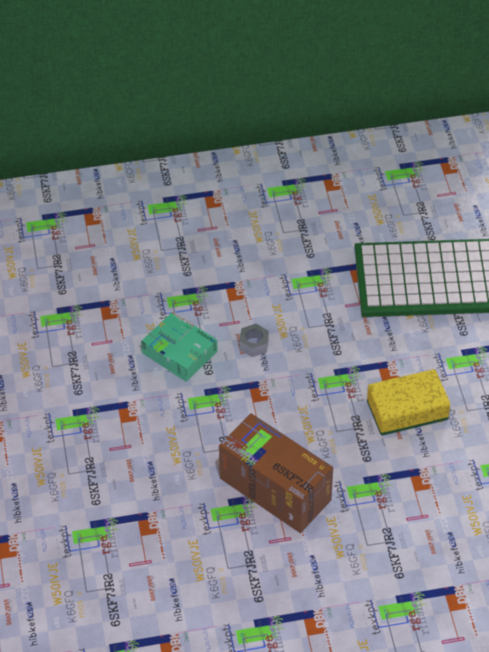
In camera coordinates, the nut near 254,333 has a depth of 2.49m.
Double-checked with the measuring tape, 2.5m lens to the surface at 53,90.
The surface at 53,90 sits 2.5m from the camera.
